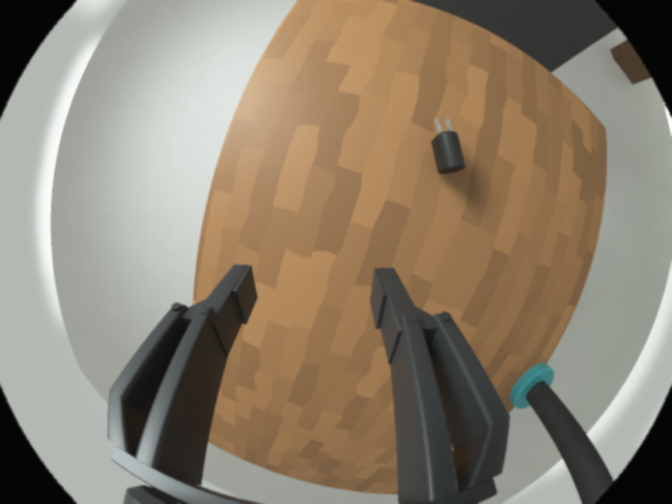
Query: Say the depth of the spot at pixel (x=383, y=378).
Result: 253 millimeters.
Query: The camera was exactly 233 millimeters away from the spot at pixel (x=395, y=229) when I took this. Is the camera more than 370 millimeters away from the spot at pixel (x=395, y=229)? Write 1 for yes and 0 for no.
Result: 0
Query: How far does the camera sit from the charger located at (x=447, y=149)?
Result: 177 millimeters.
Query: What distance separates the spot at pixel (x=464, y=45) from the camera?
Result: 176 millimeters.
